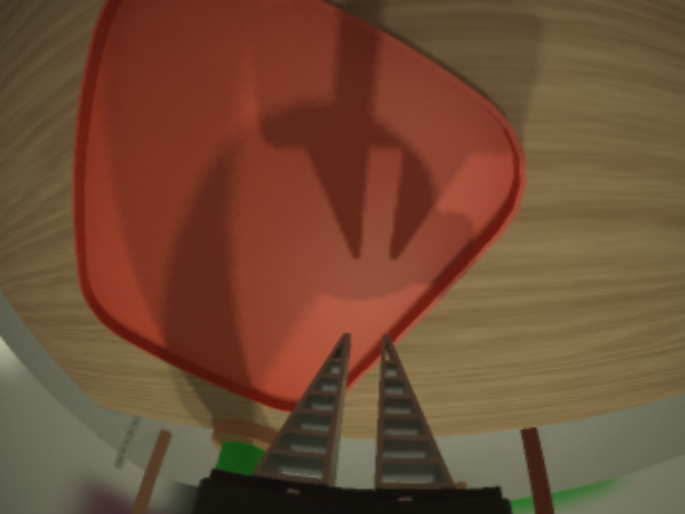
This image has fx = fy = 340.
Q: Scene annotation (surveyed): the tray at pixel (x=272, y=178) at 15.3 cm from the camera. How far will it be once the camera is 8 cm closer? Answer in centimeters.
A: 7.3 cm
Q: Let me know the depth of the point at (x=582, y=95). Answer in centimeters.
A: 11 cm
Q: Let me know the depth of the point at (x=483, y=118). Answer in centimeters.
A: 12.3 cm
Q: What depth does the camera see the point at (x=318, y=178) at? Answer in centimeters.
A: 15 cm
